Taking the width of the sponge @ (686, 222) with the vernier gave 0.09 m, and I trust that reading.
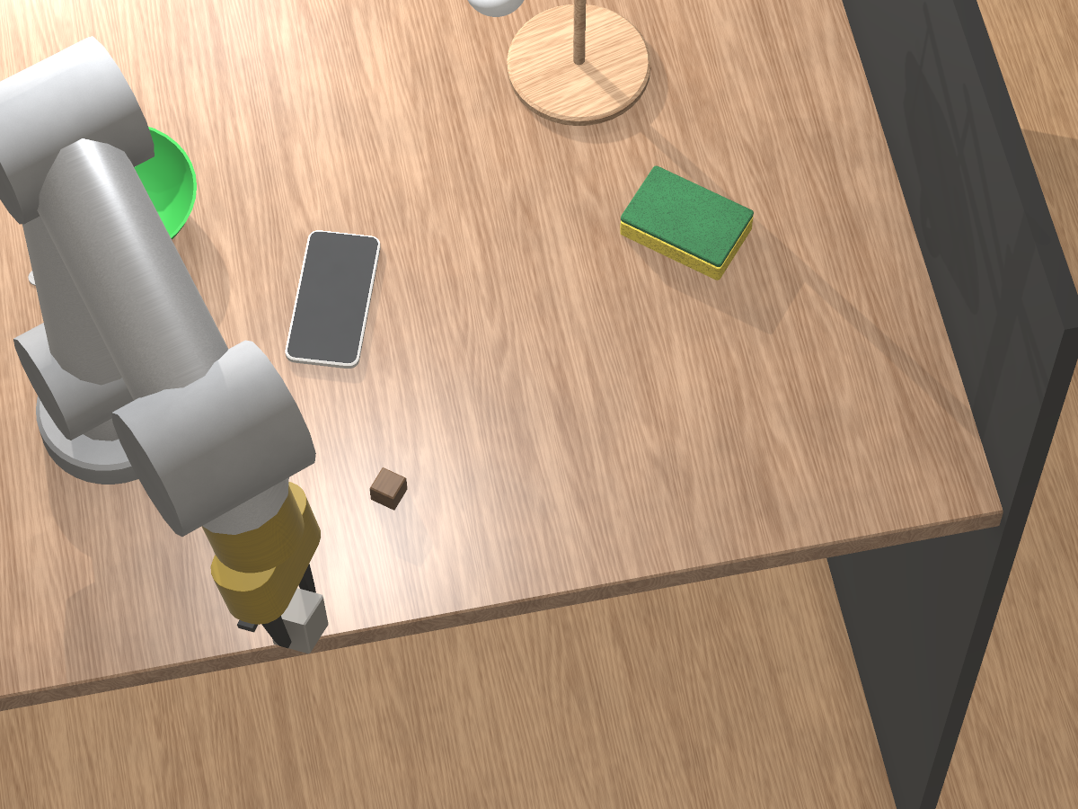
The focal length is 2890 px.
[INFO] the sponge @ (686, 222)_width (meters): 0.09
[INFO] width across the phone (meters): 0.08
